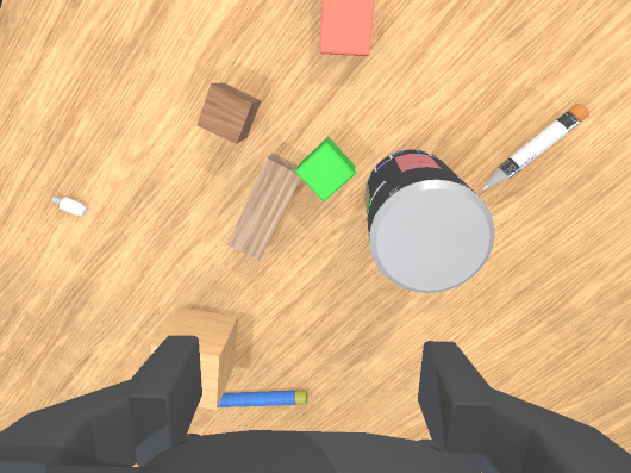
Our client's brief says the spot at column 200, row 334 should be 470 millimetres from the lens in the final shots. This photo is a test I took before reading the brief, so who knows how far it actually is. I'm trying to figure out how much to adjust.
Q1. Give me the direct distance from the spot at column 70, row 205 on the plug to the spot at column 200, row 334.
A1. 167 millimetres or so.

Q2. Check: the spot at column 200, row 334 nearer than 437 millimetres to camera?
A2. Yes.

